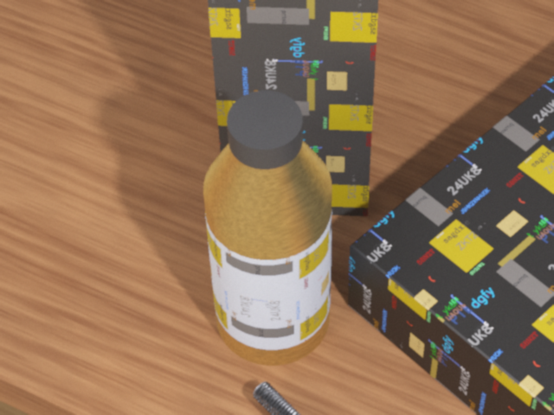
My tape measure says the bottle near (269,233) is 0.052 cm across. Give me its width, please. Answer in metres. That 0.052 cm doesn't fit this picture. I'd estimate 0.052 m.
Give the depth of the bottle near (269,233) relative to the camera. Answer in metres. 0.622 m
